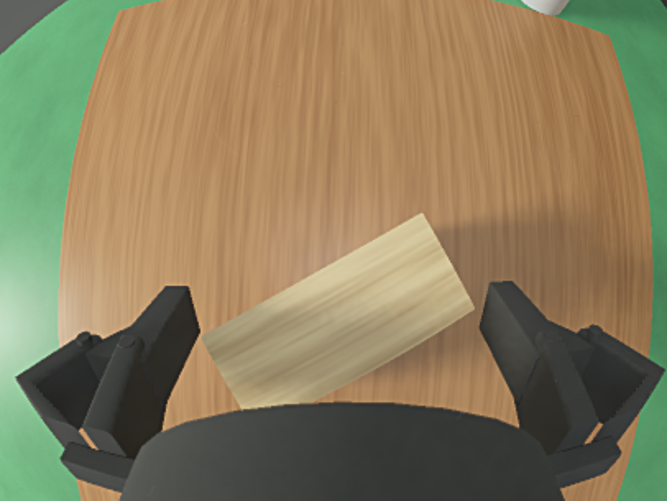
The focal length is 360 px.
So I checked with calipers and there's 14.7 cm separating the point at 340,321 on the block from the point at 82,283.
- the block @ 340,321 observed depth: 10.5 cm
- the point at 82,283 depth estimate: 15.9 cm
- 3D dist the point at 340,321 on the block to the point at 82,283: 14.7 cm
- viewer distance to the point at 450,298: 10.4 cm
